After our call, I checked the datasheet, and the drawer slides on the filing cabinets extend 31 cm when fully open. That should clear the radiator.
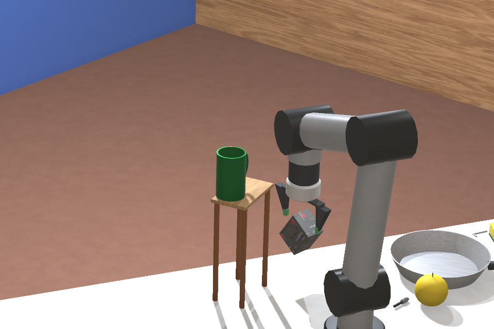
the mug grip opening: 6 cm.
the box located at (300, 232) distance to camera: 333 cm.
